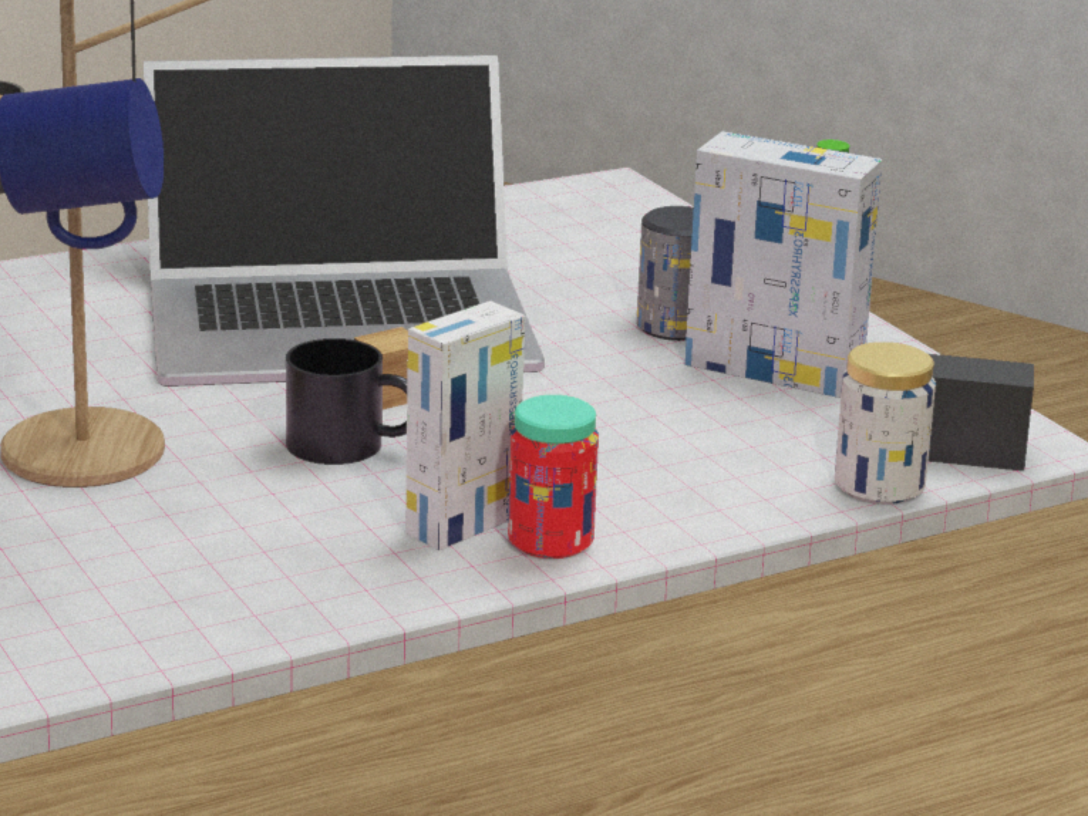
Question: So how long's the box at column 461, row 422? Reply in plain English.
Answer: That's around 0.6 ft.

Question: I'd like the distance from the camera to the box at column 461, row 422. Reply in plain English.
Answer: The depth is 6.4 ft.

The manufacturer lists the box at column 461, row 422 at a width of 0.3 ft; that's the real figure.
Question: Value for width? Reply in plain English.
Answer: It's 0.3 ft.

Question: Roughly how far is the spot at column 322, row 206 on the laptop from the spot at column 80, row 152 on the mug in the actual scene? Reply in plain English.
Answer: Straight line: 2.2 ft.

